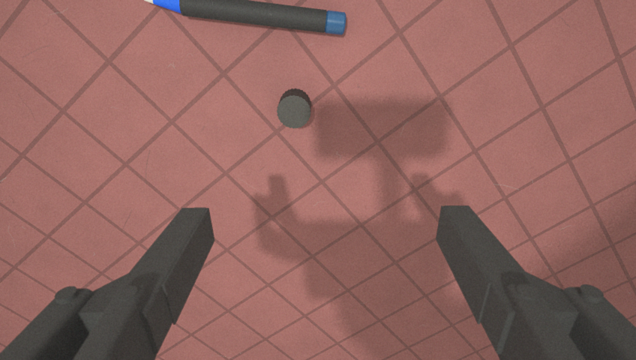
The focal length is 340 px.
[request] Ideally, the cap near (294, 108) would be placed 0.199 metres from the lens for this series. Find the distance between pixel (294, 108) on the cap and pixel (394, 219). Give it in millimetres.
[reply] Roughly 130 millimeters.
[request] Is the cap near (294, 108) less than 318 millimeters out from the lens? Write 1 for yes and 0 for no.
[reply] 1
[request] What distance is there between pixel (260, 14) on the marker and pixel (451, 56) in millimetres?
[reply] It's about 126 millimeters.
